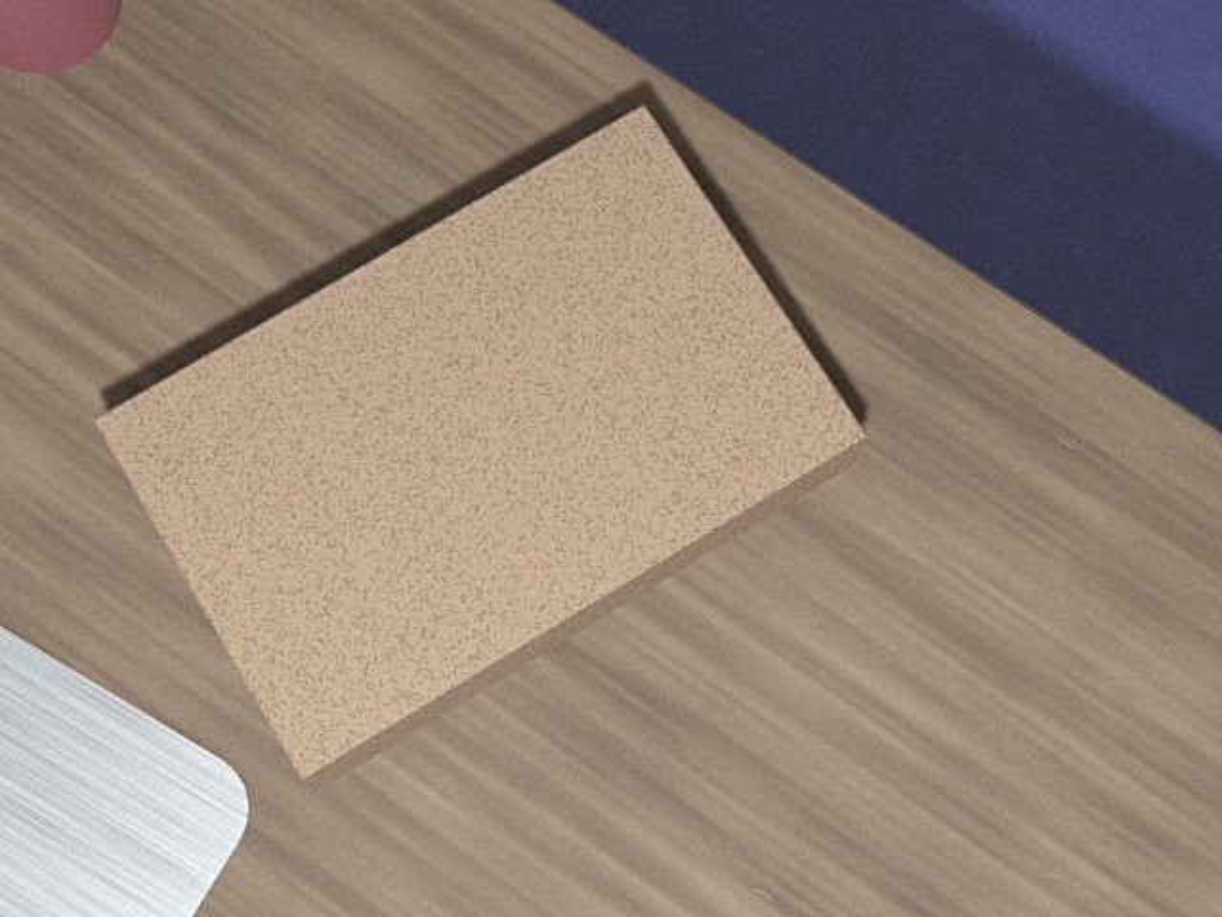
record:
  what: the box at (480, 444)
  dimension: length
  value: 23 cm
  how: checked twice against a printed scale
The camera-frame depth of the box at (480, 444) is 77 cm.
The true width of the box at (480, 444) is 15 cm.
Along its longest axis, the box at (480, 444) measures 23 cm.
